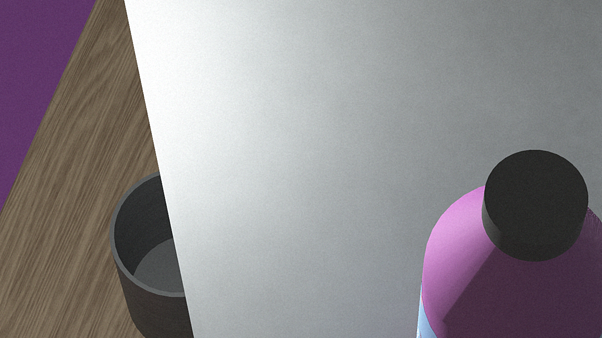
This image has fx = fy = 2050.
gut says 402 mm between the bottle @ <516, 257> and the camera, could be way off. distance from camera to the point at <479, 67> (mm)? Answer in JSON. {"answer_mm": 817}
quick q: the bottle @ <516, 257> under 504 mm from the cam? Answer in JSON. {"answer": false}
